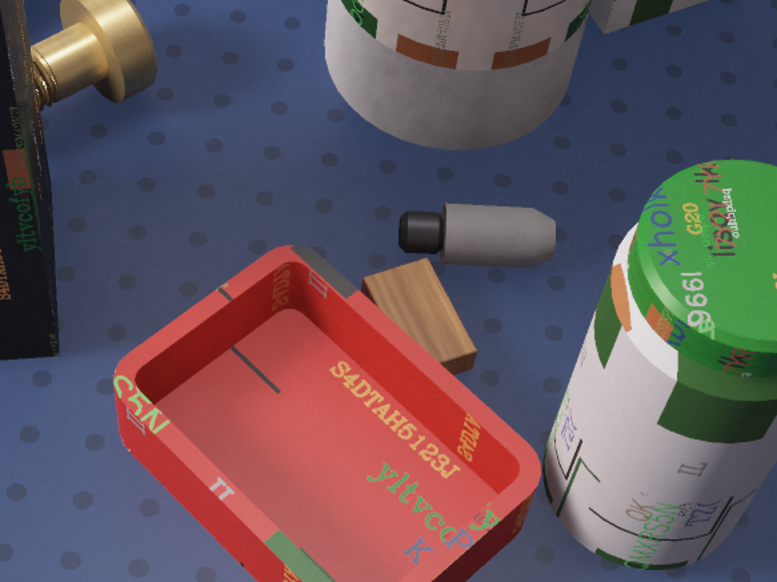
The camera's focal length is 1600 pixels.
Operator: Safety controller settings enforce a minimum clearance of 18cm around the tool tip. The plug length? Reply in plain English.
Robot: That's around 5cm.
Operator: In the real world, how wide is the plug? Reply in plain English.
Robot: That'd be about 2cm.
